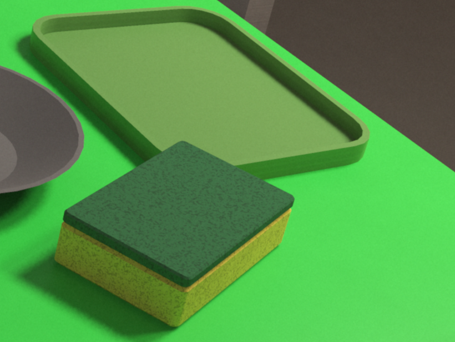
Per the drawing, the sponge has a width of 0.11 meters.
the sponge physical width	0.11 meters
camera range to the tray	1.11 meters
